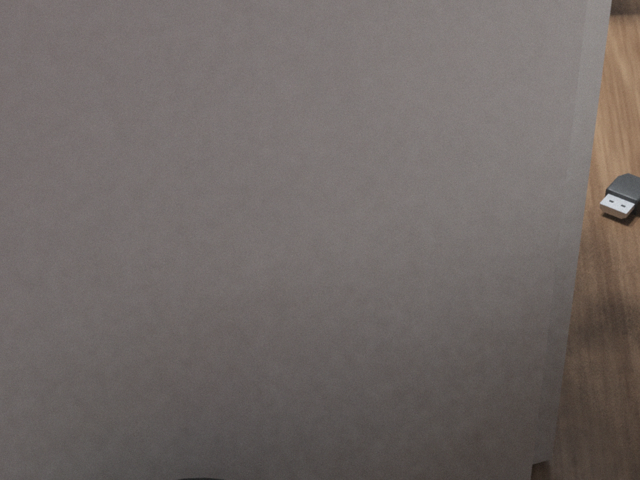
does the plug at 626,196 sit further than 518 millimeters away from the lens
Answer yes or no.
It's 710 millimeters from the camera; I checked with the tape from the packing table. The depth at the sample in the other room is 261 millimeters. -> yes
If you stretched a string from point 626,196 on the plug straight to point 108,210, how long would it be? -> 349 millimeters
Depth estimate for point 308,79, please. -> 424 millimeters
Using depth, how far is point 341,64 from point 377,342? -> 114 millimeters
